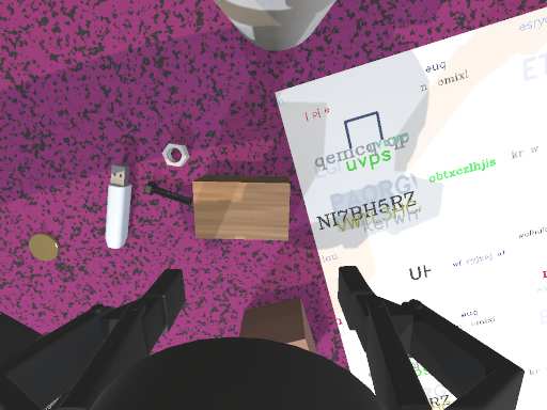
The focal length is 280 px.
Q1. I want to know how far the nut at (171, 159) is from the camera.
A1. The nut at (171, 159) sits about 17 centimetres away.

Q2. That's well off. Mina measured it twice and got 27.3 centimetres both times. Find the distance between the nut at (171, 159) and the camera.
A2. The camera is 27.3 centimetres from the nut at (171, 159).

